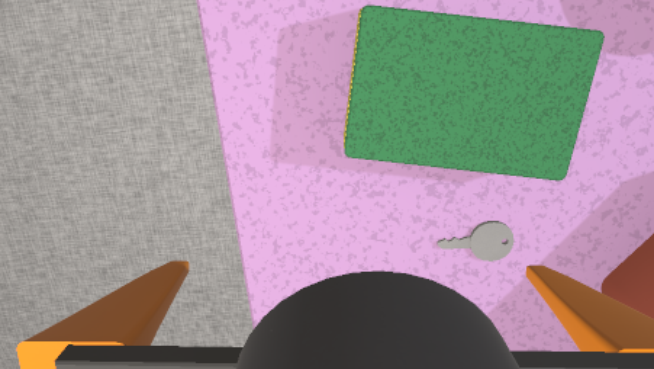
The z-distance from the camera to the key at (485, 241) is 11 inches.
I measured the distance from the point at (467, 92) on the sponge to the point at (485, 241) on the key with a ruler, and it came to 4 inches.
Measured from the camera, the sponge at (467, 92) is 9 inches away.
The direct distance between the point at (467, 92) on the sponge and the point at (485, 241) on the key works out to 4 inches.
